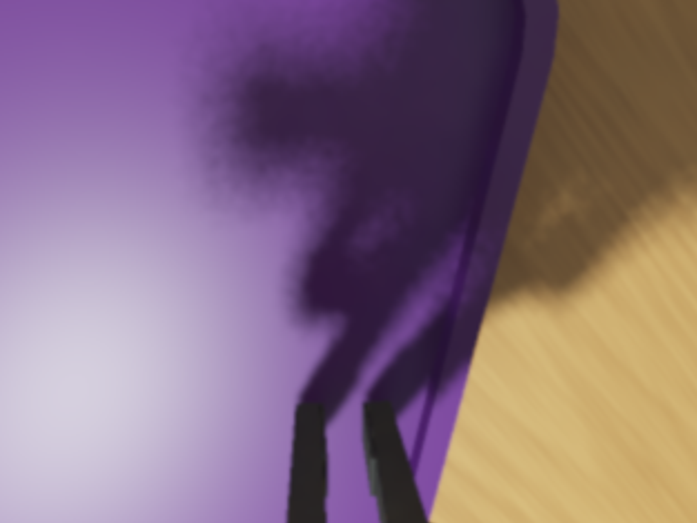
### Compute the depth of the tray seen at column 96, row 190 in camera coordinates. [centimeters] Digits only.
15.3

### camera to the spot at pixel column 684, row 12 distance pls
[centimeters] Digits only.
15.3

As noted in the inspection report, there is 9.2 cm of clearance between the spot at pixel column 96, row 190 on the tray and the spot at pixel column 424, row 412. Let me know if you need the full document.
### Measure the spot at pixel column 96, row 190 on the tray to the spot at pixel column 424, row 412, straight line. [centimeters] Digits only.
9.2

